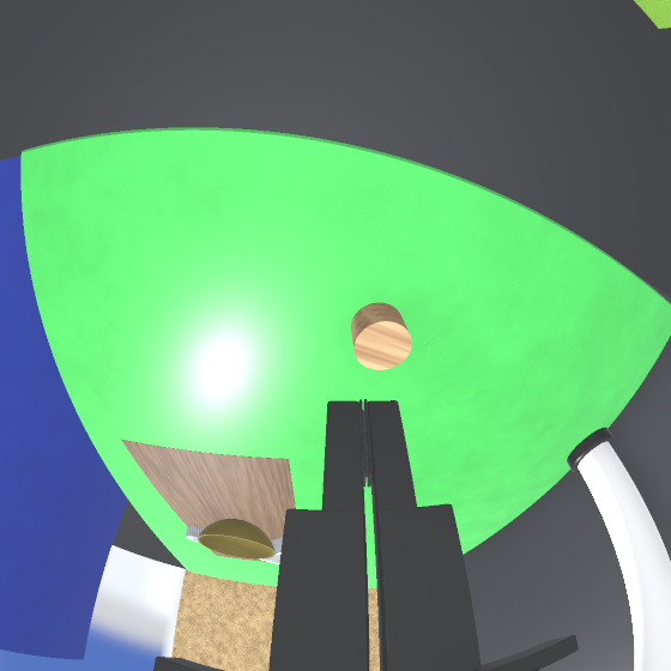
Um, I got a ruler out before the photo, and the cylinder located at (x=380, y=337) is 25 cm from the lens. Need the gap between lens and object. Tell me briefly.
It's 25 cm, as stated.
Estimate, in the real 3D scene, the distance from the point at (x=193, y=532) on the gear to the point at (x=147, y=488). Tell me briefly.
Straight line: 18.5 cm.
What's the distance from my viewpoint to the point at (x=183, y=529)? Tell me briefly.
58.7 cm.
